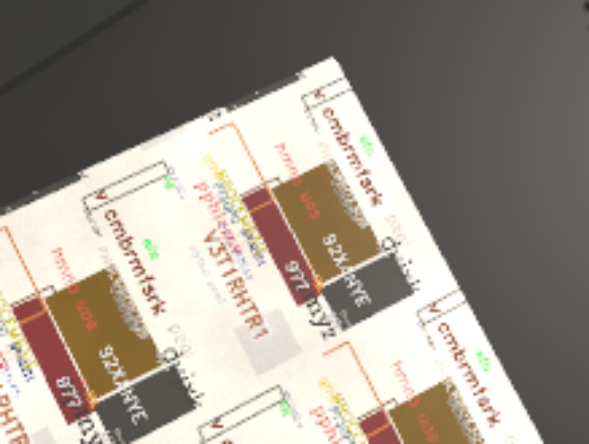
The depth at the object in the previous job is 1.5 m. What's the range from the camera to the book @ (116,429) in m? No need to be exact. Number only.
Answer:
0.24
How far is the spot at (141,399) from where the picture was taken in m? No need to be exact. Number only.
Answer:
0.25
